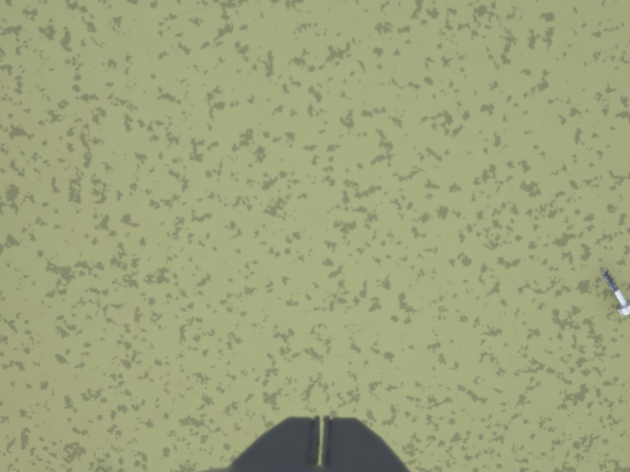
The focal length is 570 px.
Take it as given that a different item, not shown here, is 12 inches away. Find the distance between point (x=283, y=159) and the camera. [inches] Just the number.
9.1

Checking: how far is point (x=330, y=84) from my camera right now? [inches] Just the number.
9

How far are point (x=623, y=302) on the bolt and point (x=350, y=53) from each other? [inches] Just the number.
6

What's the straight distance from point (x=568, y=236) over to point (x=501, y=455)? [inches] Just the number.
4

